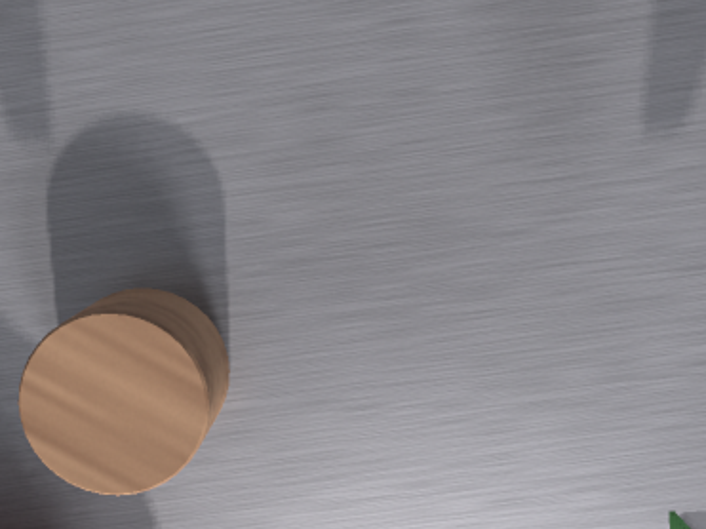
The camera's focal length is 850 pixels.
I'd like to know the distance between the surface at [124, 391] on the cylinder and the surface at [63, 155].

4.8 centimetres

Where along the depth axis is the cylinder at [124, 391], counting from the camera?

15.3 centimetres

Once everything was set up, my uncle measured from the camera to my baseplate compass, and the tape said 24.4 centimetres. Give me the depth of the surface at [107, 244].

16.9 centimetres

